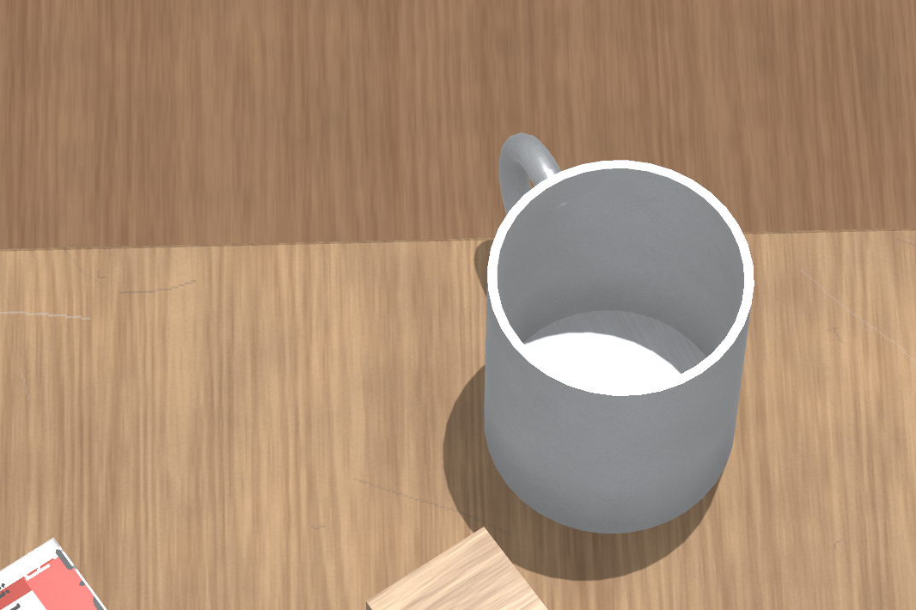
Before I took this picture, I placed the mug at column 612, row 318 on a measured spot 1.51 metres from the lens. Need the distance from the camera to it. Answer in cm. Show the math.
Depth ≈ 151.0 cm (given)
Answer: 151.0 cm
